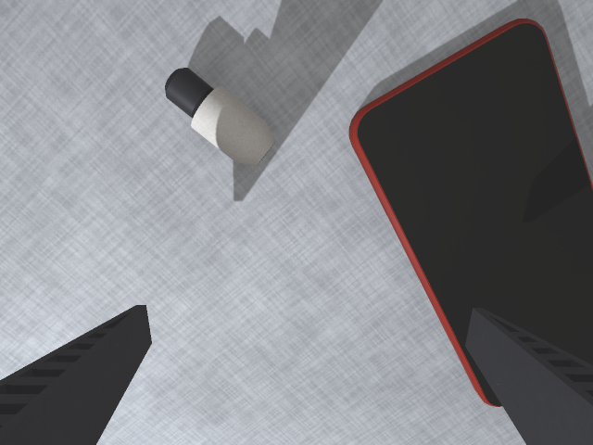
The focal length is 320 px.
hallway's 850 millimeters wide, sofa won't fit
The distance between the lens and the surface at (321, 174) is 127 millimeters.
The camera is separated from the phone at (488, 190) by 121 millimeters.
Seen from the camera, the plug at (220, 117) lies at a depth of 103 millimeters.
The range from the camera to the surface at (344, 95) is 119 millimeters.
